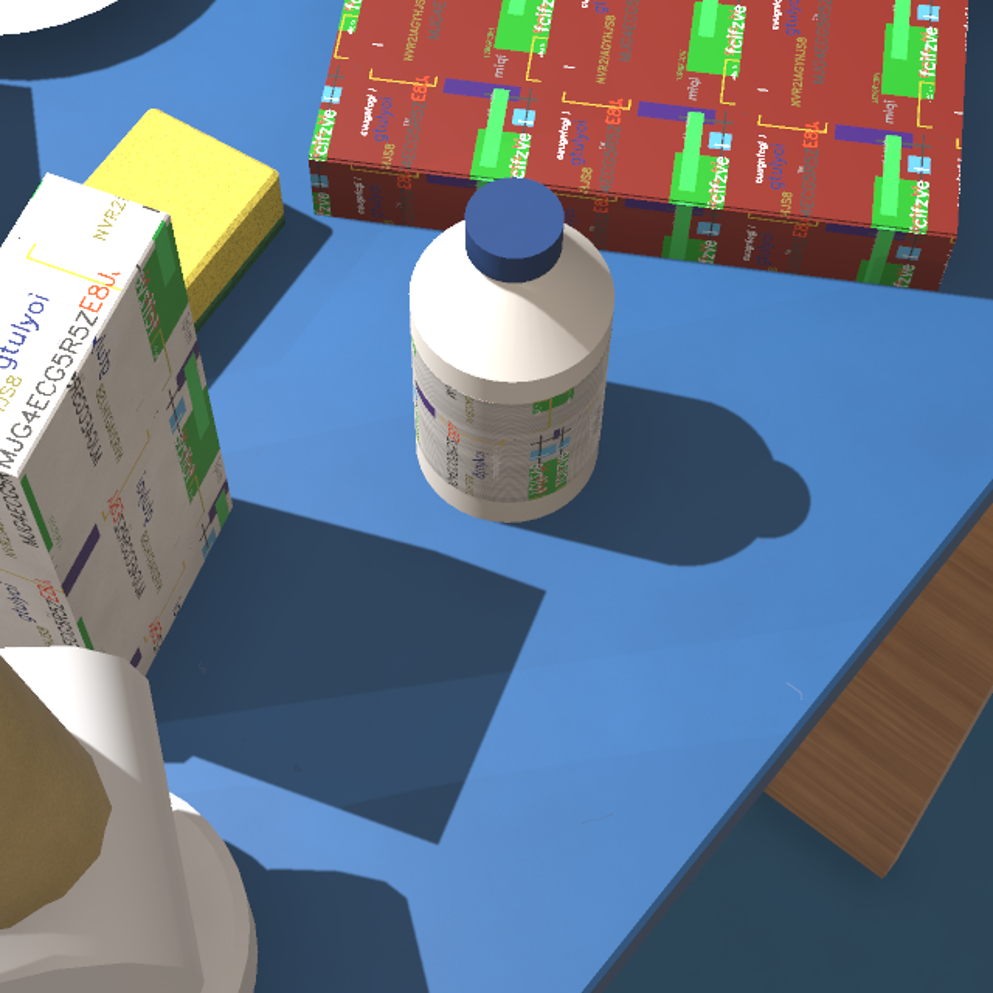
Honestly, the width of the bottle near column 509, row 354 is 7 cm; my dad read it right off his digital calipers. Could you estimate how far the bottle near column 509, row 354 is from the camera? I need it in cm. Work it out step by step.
Real size = 7.0 cm (as stated)
Endpoints: (411, 349), (608, 349)
Size in the image = 608 − 411 = 197 px
Focal length ≈ 2070 px
Depth = focal length × real size ÷ size in the image = 2070 × 7.0 ÷ 197 = 73.6 cm
